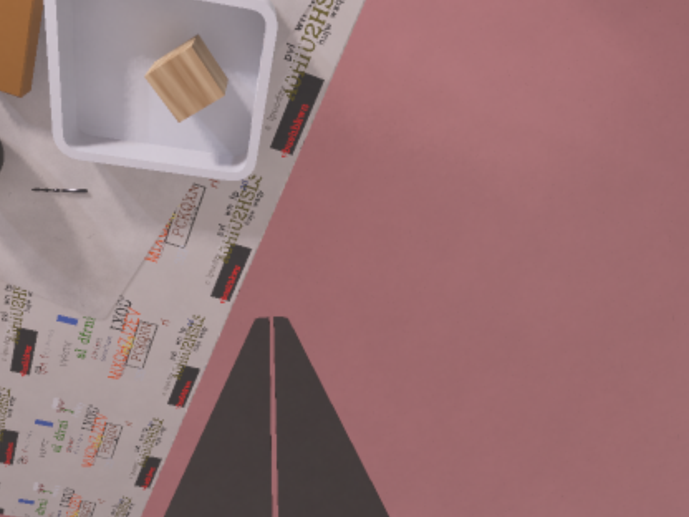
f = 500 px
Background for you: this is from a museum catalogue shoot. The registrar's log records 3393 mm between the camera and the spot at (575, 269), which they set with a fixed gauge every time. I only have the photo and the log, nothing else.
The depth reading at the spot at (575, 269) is 3393 mm.
